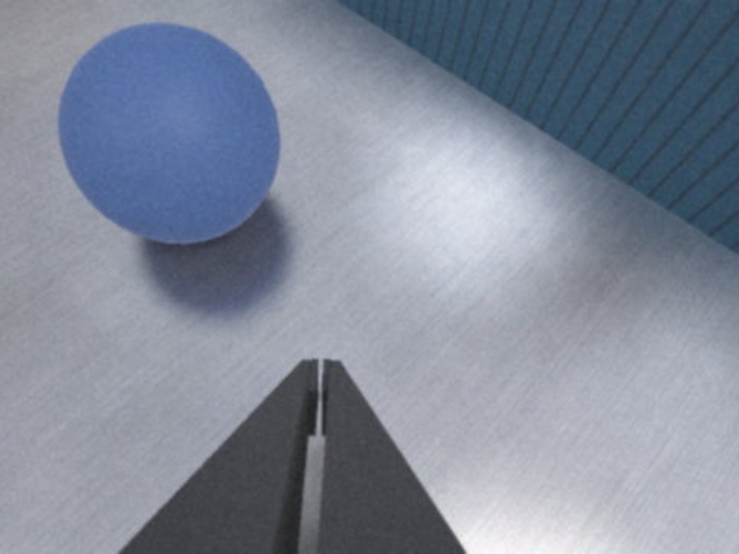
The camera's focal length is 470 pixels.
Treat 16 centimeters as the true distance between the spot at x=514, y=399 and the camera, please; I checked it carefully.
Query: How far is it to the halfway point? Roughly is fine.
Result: 8 centimeters
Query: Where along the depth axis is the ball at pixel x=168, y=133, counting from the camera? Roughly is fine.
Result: ~12 centimeters
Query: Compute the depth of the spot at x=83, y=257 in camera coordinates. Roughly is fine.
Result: ~17 centimeters
